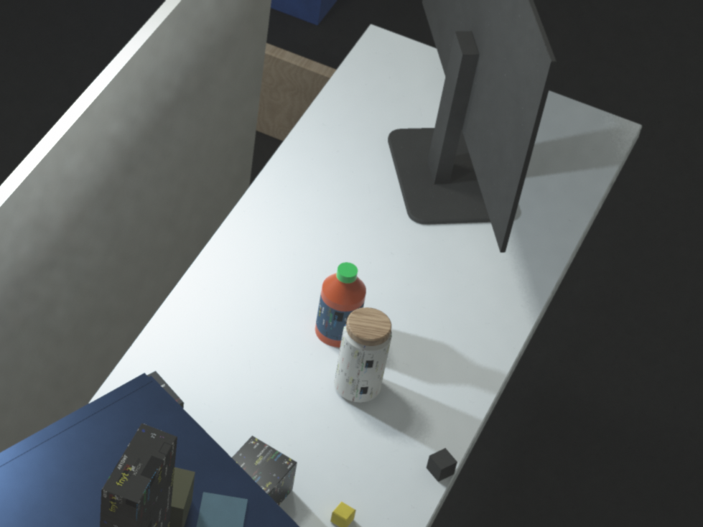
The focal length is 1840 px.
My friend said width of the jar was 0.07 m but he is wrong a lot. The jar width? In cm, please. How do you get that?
Distance: about 259.6 cm
Edge pixels: (339, 349), (386, 359)
Apparent span = sqrt((386 - 339)^2 + (359 - 349)^2) = 48 px
Real span = distance * apparent span / focal length = 259.6 * 48 / 1840 = 6.8 cm
